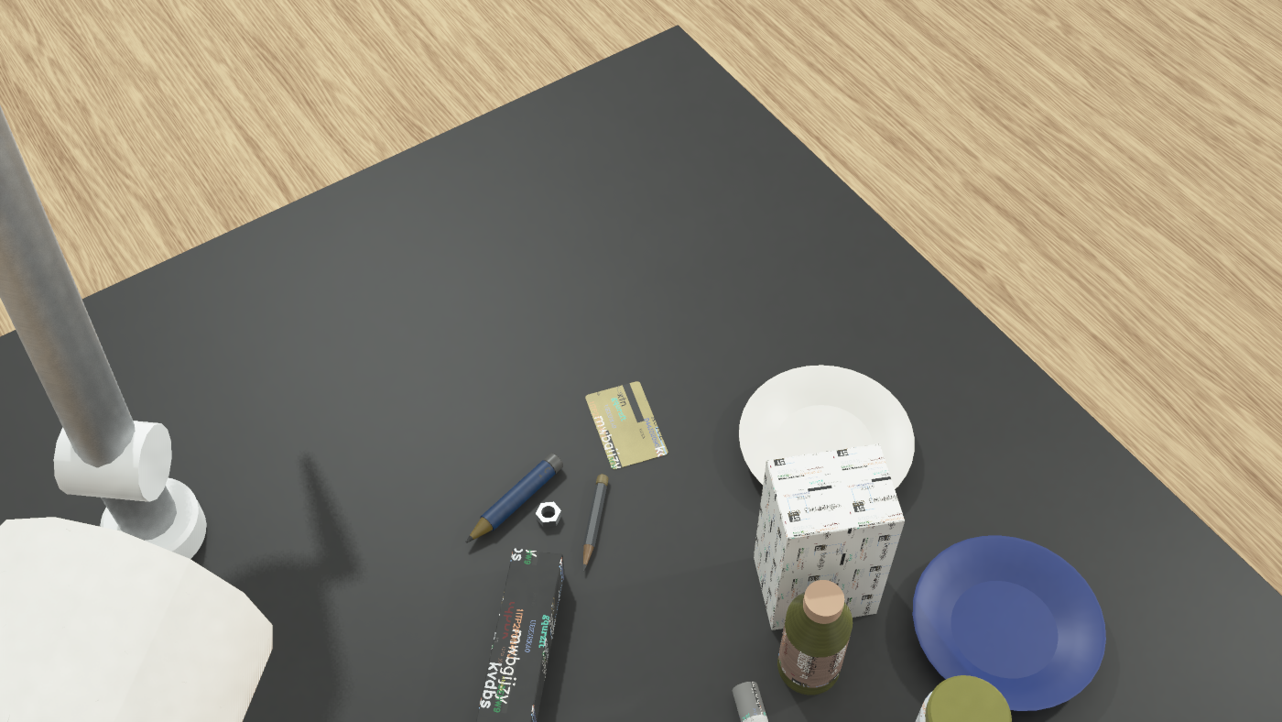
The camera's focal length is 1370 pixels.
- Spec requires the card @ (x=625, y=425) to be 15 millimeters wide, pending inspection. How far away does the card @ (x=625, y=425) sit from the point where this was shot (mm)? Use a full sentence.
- The distance from the camera to the card @ (x=625, y=425) is 1265 millimeters.
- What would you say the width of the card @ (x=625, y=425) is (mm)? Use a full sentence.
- For the card @ (x=625, y=425), the width is 53 millimeters.
